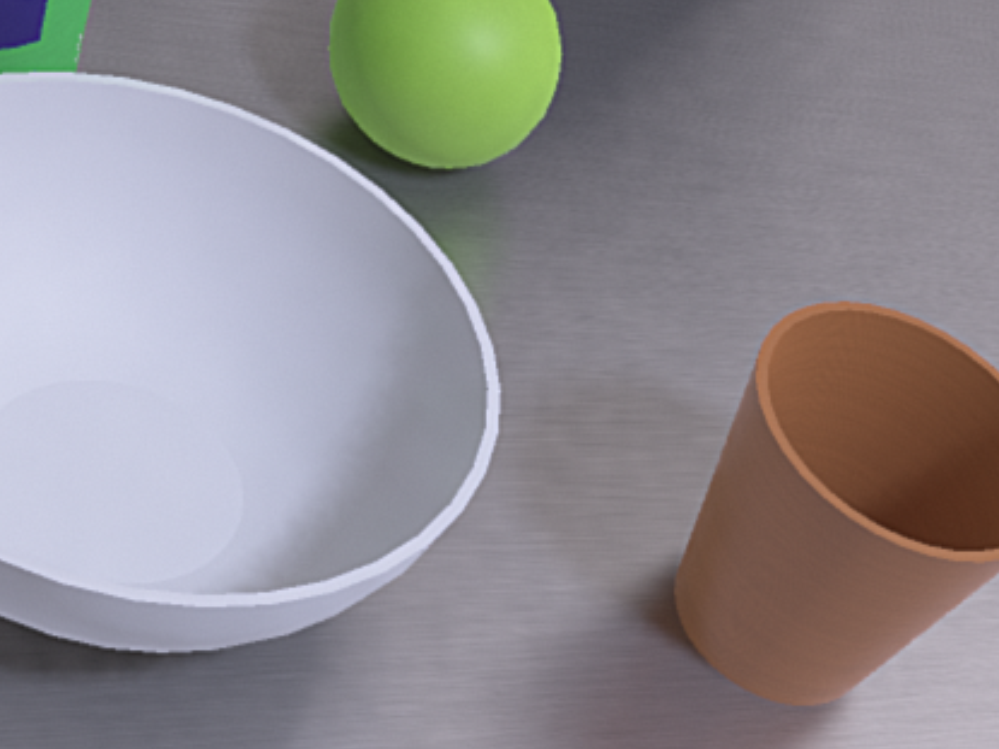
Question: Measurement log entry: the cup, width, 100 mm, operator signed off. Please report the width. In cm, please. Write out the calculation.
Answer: Actual size: about 10.0 cm (given)
So the width is 10.0 cm.
